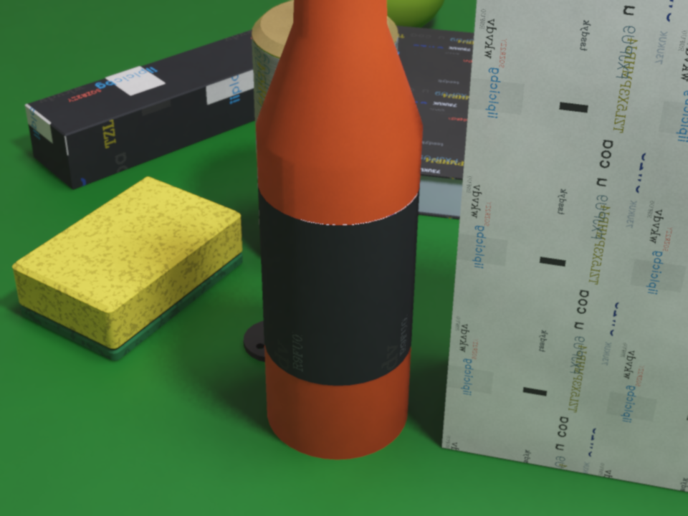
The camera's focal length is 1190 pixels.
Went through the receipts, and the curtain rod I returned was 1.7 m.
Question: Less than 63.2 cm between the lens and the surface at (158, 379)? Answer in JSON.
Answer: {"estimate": true}

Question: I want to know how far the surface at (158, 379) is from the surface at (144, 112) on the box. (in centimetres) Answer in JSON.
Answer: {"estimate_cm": 18.9}

